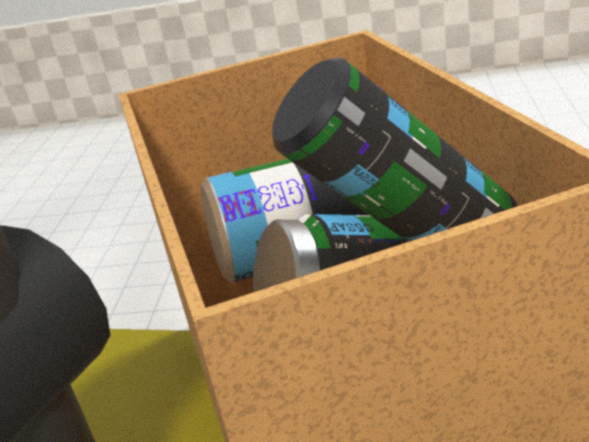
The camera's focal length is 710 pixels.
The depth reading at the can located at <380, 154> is 32.3 centimetres.
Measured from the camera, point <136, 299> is 68.4 centimetres away.
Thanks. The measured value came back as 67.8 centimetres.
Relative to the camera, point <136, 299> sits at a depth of 67.8 centimetres.
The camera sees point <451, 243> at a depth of 28.9 centimetres.
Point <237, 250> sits 45.2 centimetres from the camera.
